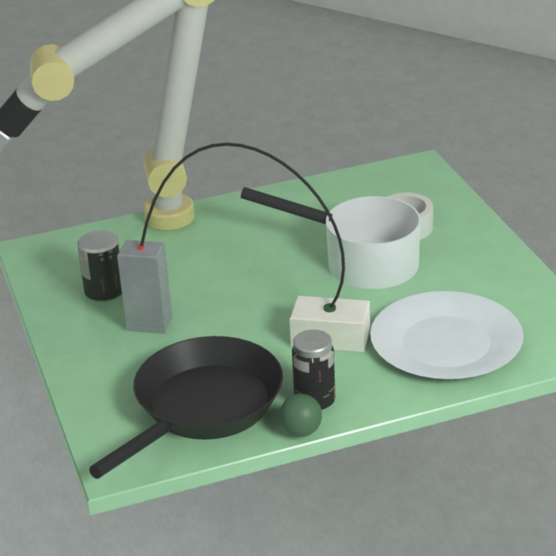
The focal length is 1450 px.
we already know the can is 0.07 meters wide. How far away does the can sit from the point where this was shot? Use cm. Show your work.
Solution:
Physical span ~ 7.0 cm (given)
Edges: (80, 268), (118, 263)
Span in the image = sqrt((118 - 80)**2 + (268 - 263)**2) = 38 px
Distance = focal length * physical span / span in the image = 1450 * 7.0 / 38 = 267.1 cm
